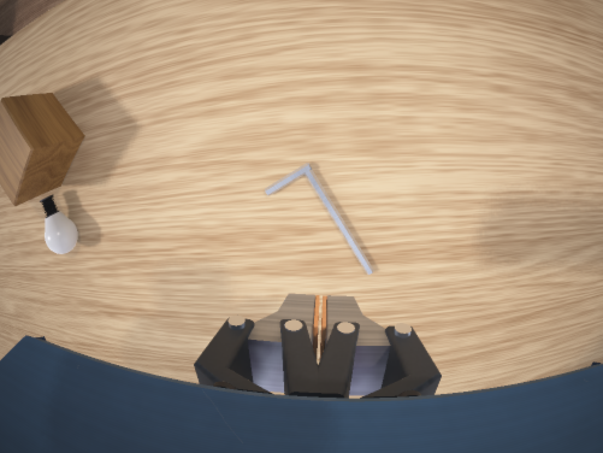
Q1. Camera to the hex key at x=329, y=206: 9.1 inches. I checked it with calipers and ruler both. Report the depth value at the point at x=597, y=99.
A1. 6.7 inches

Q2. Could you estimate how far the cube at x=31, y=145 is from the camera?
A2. 6.8 inches

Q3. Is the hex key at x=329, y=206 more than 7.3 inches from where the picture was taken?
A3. yes

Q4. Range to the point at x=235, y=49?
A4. 7.9 inches

